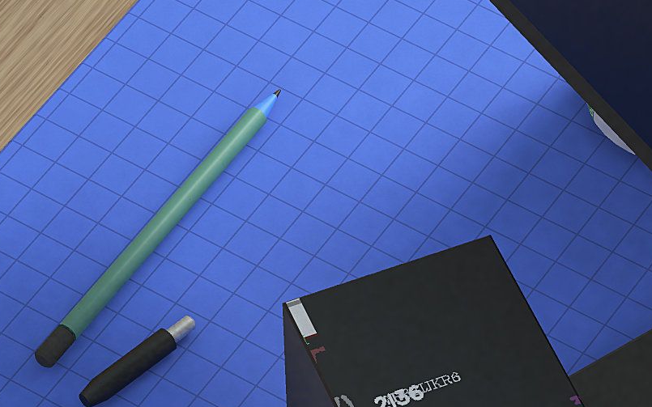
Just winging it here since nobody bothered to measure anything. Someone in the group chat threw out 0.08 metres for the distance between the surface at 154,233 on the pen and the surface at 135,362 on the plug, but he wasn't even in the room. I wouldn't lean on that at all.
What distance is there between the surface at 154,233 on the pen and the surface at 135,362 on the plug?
roughly 0.06 metres
